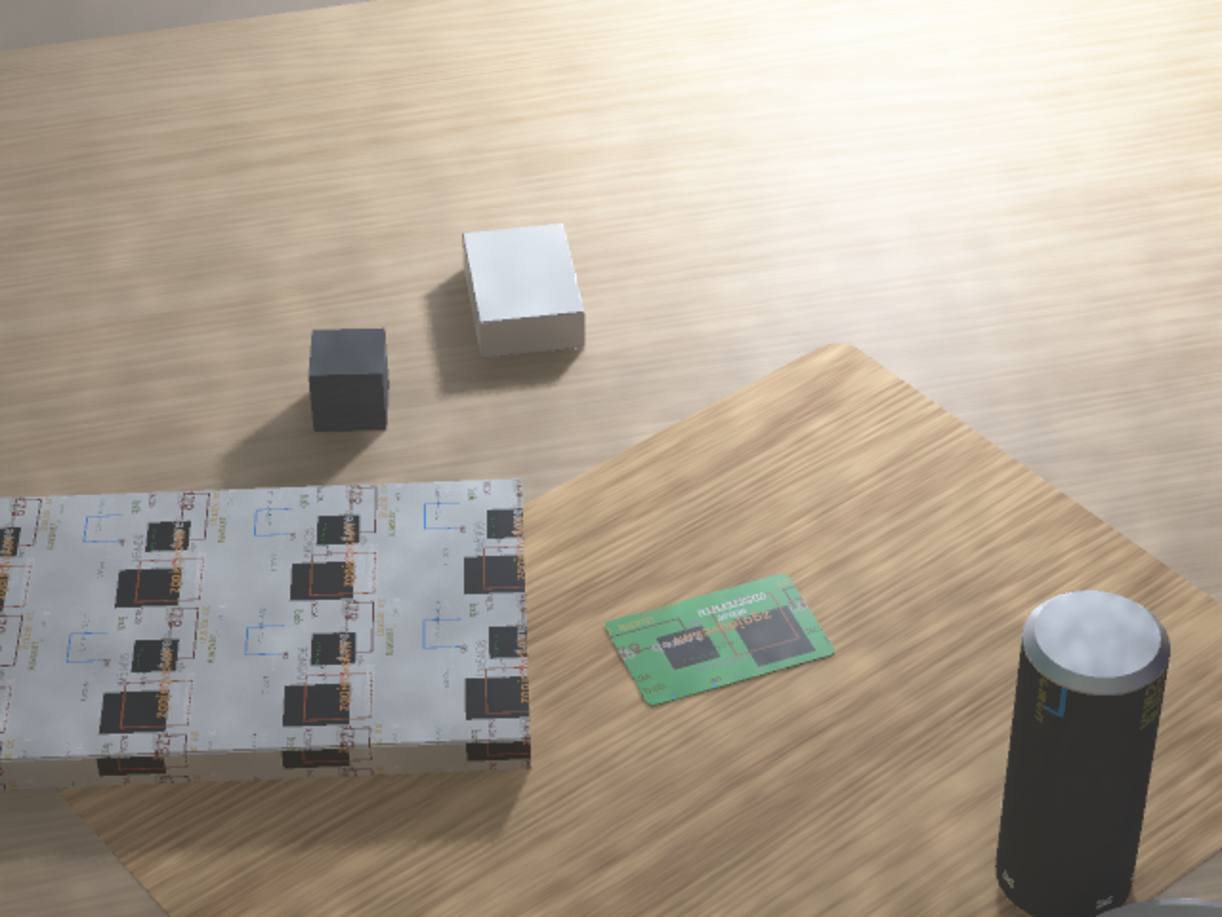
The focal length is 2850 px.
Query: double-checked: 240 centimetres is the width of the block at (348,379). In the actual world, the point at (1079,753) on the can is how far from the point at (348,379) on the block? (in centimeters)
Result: 42.4 centimetres
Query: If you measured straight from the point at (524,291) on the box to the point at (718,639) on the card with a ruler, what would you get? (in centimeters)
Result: 23.6 centimetres
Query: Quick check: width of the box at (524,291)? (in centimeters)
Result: 5.2 centimetres
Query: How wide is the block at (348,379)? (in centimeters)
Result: That 240 centimetres doesn't fit this picture. I'd estimate 3.6 centimetres.
